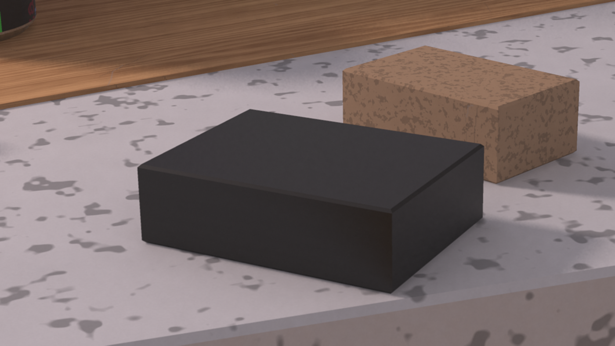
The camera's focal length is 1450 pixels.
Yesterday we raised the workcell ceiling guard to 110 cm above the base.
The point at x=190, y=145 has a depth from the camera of 40 cm.
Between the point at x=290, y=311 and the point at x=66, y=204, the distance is 10 cm.
